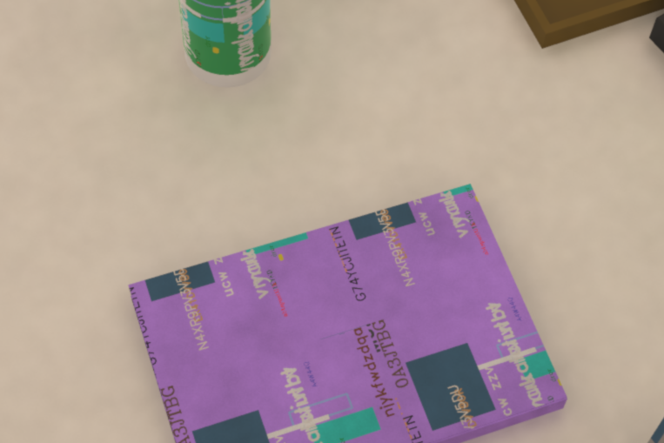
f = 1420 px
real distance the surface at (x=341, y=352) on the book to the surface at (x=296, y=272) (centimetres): 6
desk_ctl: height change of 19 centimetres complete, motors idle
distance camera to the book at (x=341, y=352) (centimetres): 86
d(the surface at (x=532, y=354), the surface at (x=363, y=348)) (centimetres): 10.3
